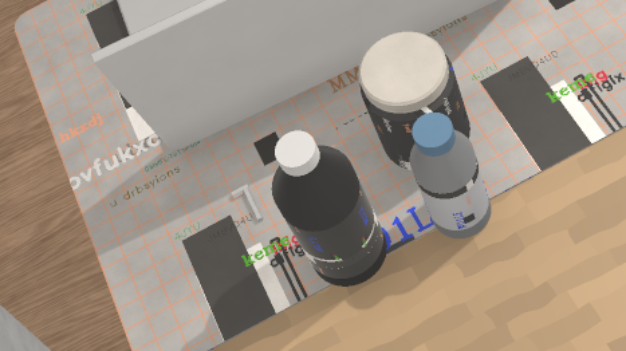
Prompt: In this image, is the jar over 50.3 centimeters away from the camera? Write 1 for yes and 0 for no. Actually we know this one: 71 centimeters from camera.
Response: 1

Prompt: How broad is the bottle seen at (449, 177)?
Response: 3.5 centimeters

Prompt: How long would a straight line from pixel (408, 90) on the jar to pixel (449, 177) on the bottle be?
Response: 5.8 centimeters

